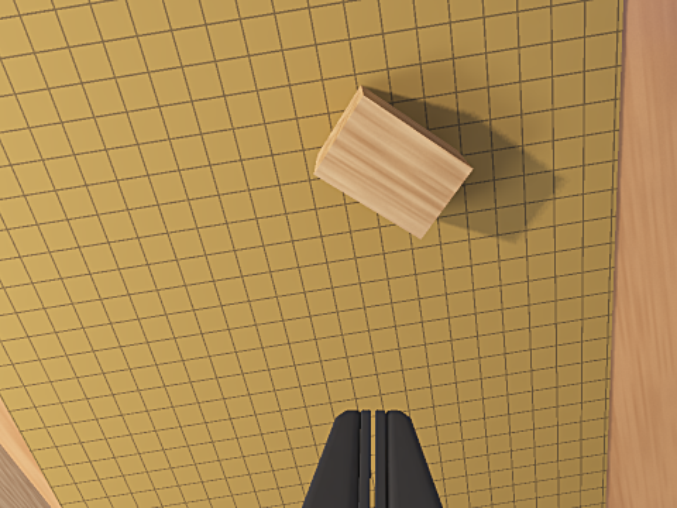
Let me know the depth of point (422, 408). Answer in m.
Relative to the camera, point (422, 408) sits at a depth of 0.282 metres.

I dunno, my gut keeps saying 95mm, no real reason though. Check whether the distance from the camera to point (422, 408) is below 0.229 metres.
No

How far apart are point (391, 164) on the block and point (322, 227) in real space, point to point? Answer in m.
A string stretched from point (391, 164) on the block to point (322, 227) would measure 0.055 metres.

